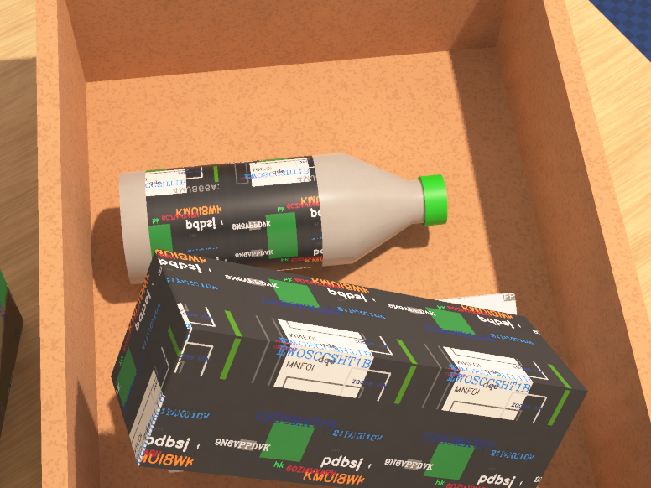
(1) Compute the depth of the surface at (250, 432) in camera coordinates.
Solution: 52 centimeters.
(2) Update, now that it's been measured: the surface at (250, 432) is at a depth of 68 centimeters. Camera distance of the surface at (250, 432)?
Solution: 68 centimeters.
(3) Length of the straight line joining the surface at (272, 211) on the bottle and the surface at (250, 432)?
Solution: 28 centimeters.
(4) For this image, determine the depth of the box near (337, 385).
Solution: 68.3 centimeters.
